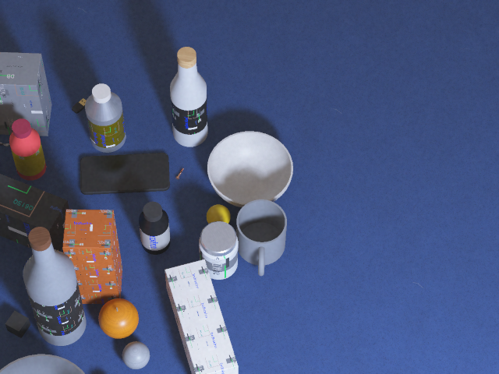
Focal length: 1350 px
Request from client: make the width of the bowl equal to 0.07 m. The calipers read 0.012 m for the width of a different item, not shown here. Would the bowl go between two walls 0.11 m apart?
No
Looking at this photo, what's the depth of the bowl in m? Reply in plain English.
2.3 m from the camera.
